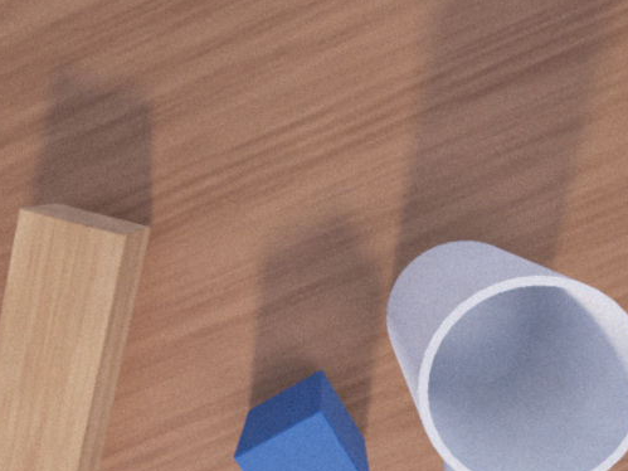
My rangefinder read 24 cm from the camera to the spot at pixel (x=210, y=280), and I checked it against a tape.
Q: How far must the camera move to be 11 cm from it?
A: That would be 13 cm.
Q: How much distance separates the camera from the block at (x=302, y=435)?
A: It's 20.3 cm away.
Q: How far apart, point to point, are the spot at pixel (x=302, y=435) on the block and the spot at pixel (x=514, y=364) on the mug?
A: 11 cm
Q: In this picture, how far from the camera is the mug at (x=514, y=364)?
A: 23.7 cm from the camera.
